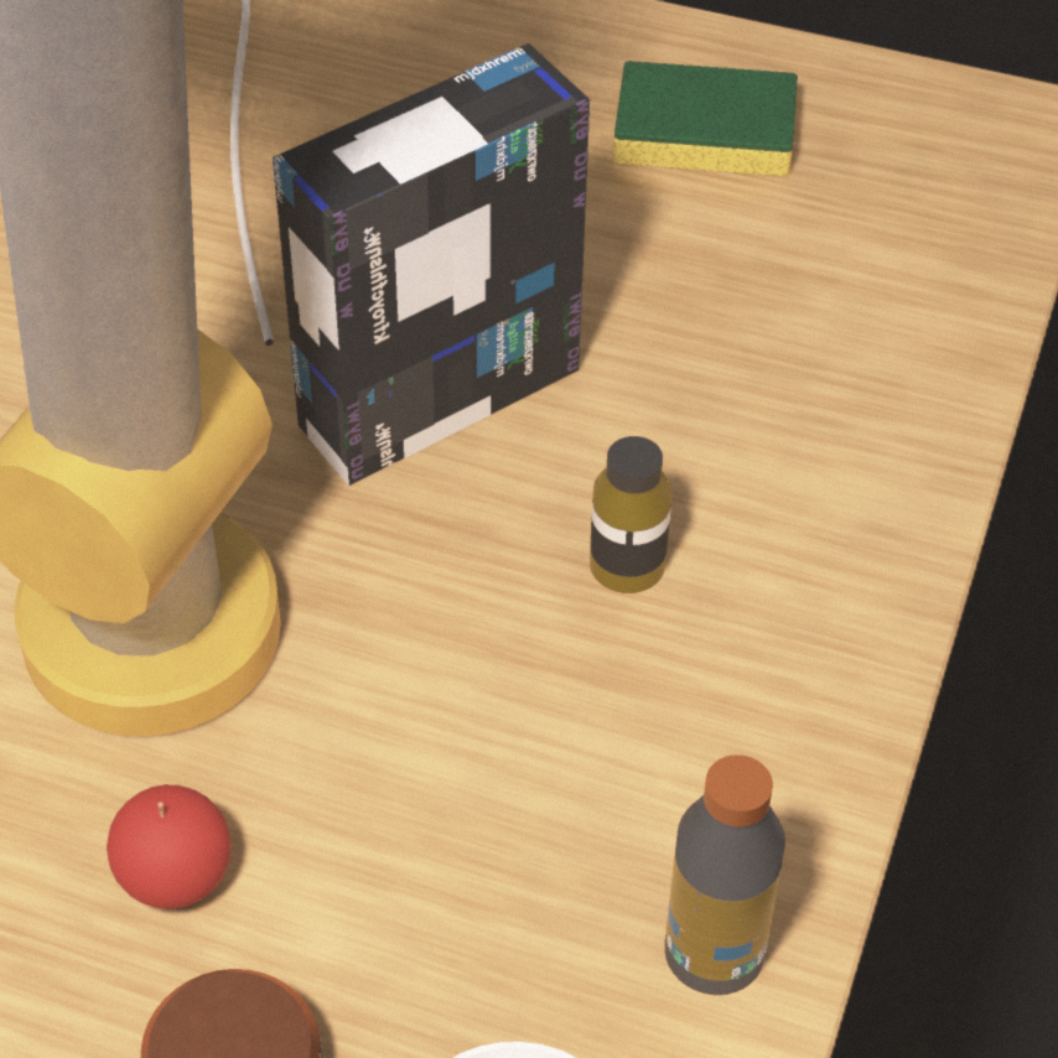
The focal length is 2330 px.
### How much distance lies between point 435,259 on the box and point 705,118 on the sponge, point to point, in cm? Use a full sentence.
The vector from point 435,259 on the box to point 705,118 on the sponge has a length of 33 centimetres.

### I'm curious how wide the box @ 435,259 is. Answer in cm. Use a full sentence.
In reality, the box @ 435,259 is 18 centimetres wide.

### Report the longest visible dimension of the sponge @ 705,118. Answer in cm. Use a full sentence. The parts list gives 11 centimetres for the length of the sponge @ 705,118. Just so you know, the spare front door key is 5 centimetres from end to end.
The true length of the sponge @ 705,118, not its pixel size, is 11 centimetres.

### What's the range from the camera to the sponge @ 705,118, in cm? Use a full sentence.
The camera sees the sponge @ 705,118 at a depth of 146 centimetres.

